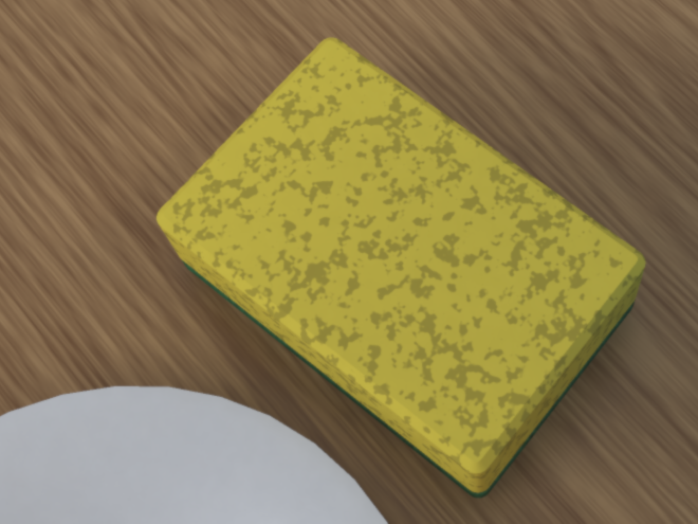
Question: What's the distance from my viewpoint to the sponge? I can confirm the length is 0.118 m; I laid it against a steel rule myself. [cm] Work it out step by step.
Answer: Real size ≈ 11.8 cm (your figure)
Endpoints: (239, 127), (571, 386)
Size in the image = √((571 - 239)² + (386 - 127)²) = 421 px
Focal length ≈ 1280 px
Depth = focal length · real size / size in the image = 1280 · 11.8 / 421 = 35.9 cm
